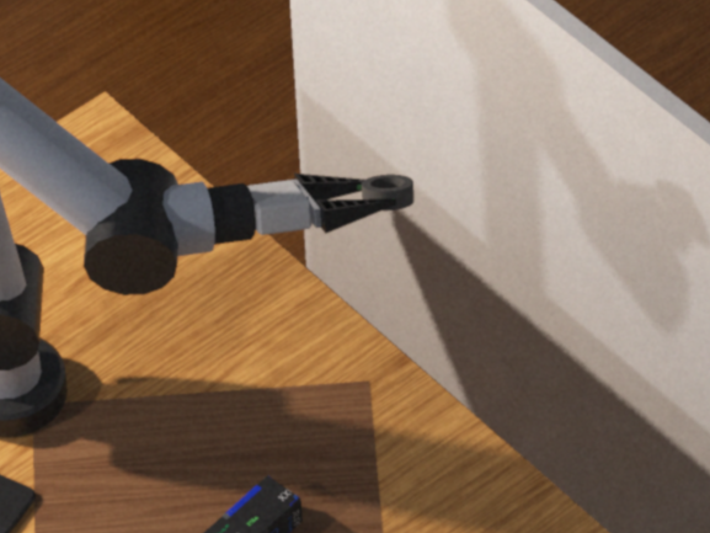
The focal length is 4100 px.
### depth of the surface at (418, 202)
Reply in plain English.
The depth is 14.6 feet.

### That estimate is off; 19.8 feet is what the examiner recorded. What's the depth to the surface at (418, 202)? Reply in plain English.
It's 19.8 feet, as stated.

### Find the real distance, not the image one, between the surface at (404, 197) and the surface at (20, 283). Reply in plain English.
It comes to 1.7 feet.

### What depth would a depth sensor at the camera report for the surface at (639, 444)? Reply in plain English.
Depth: 19.3 feet.

